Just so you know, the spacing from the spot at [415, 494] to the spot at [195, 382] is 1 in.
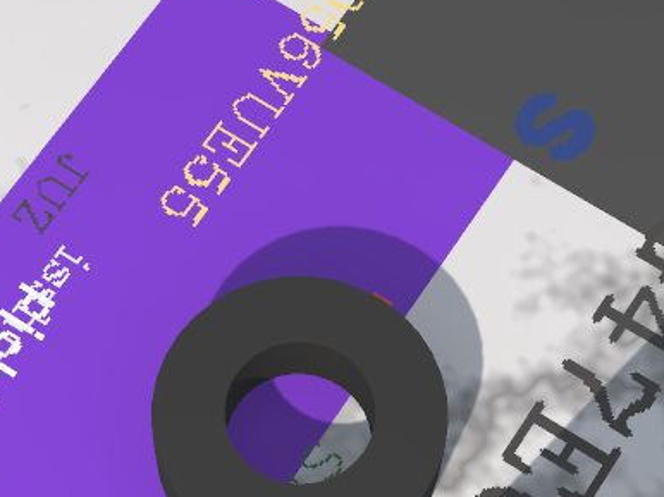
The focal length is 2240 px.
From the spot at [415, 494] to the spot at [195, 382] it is 1 in.
